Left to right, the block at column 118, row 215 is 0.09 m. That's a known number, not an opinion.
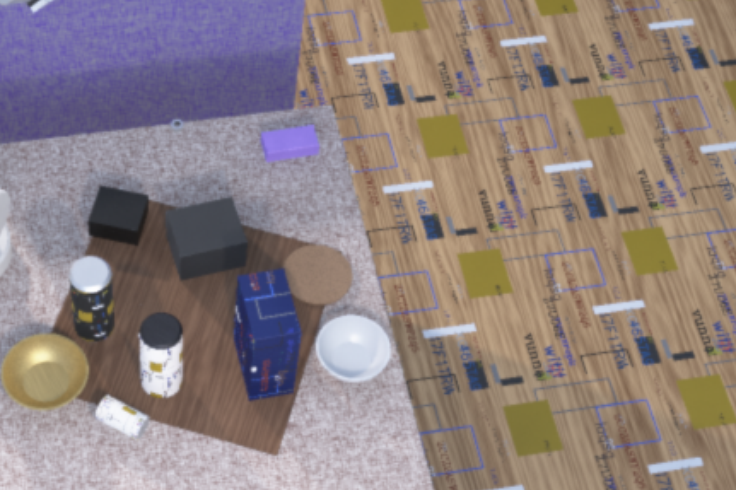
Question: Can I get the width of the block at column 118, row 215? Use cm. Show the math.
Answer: Actual size = 9.0 cm (from the question)
No estimate is needed, so the answer is 9.0 cm.
